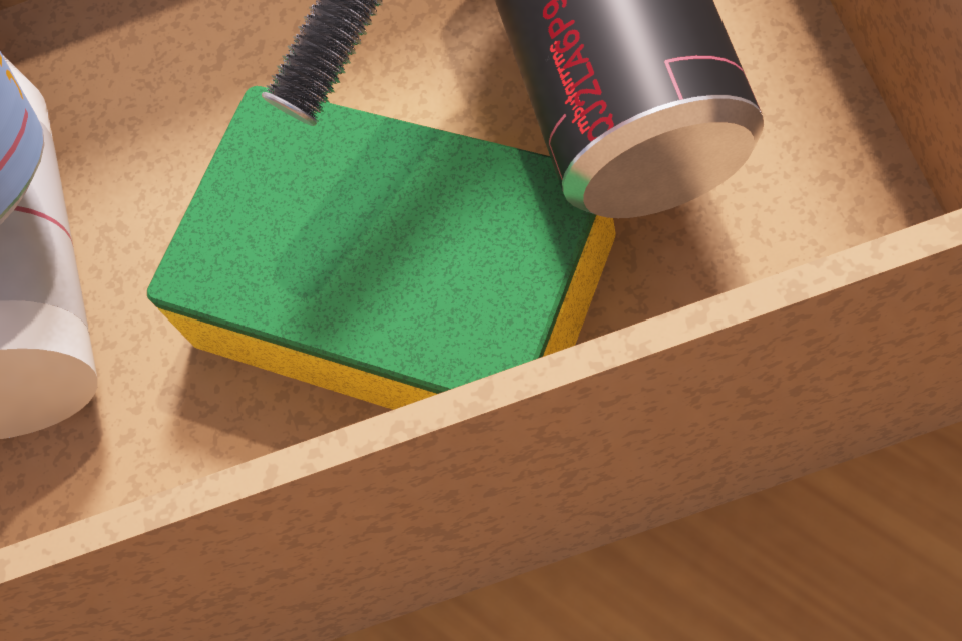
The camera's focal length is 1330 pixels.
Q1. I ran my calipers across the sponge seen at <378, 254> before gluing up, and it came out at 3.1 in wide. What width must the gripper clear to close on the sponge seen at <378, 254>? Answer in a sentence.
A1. That's given as 3.1 in.

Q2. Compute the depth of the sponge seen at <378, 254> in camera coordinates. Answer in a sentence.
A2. The camera is 14.1 in from the sponge seen at <378, 254>.

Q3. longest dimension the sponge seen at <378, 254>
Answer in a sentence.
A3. It's 4.6 in long.

